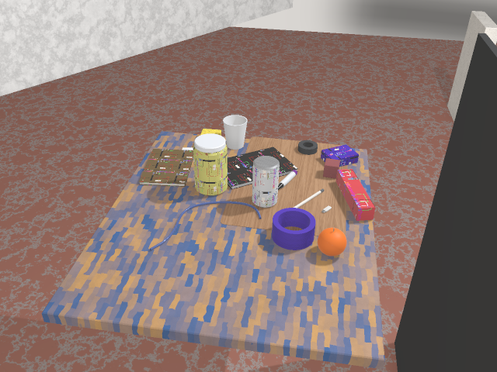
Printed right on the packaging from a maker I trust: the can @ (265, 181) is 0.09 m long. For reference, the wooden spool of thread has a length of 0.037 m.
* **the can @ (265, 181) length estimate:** 0.09 m.
